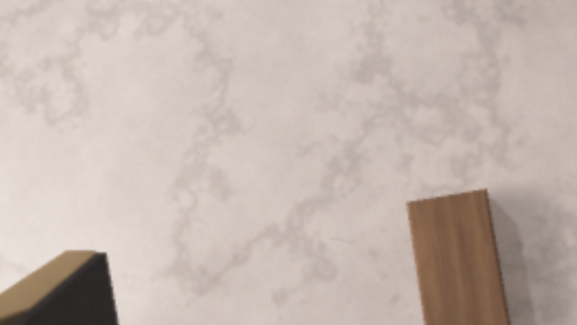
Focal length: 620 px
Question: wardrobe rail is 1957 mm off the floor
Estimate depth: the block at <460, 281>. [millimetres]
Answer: 241 mm

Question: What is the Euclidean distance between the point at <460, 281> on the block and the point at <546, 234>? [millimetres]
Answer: 44 mm

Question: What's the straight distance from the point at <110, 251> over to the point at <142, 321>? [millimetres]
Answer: 36 mm

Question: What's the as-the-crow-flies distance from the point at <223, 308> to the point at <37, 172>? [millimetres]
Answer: 115 mm

